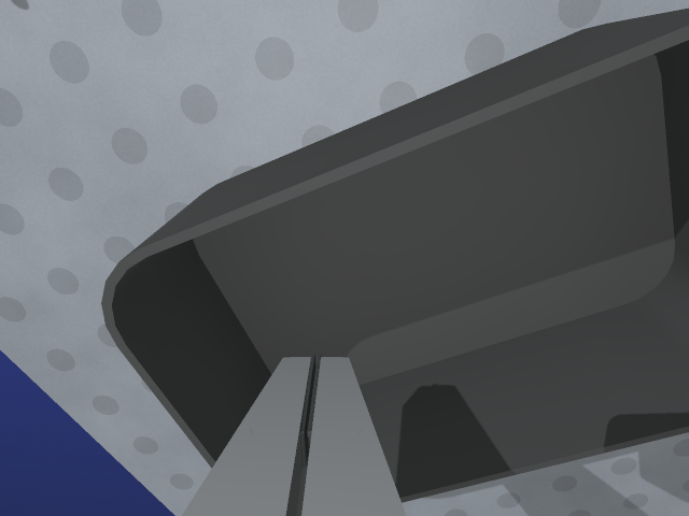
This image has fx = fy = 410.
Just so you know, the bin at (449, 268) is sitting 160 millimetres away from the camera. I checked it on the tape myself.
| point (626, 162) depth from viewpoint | 142 millimetres |
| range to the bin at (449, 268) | 160 millimetres |
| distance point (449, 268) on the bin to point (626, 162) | 70 millimetres |
